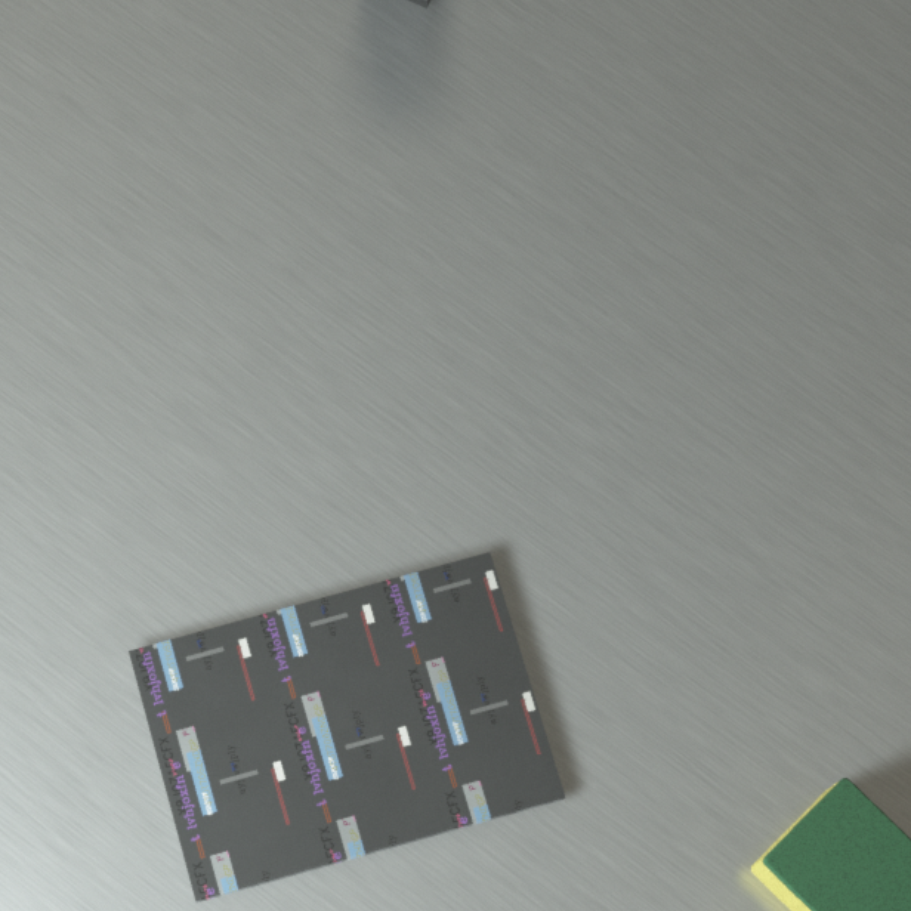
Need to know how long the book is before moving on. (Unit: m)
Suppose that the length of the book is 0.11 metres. 0.11 metres
